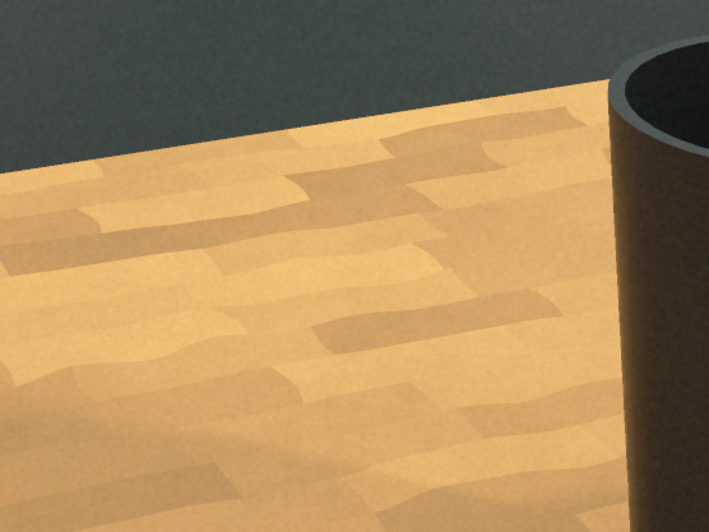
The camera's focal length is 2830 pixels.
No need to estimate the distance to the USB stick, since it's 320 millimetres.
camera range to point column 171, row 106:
2770 millimetres
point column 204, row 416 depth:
619 millimetres
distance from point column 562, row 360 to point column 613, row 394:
20 millimetres
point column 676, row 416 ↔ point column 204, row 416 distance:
151 millimetres
